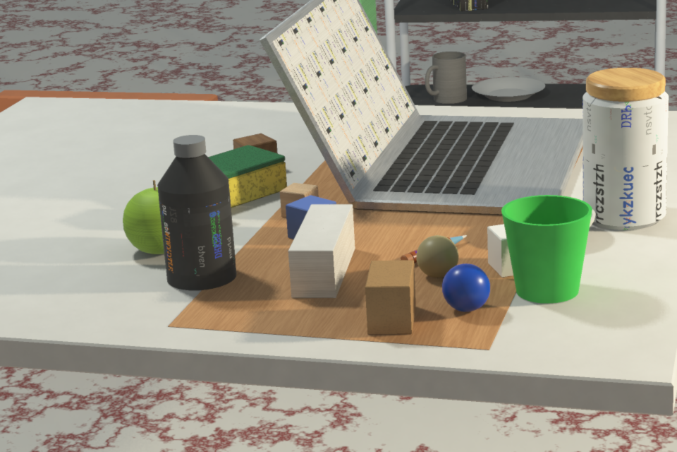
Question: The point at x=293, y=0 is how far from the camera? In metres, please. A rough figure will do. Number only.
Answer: 5.8

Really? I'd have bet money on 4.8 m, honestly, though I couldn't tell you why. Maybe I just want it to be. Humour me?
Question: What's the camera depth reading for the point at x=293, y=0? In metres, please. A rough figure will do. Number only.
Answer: 5.8

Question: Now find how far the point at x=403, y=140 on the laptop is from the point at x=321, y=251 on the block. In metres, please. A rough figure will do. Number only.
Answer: 0.4

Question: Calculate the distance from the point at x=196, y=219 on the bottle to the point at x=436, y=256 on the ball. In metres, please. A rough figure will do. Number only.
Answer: 0.2

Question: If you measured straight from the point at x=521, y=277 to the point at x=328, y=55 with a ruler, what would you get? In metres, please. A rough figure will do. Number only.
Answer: 0.5

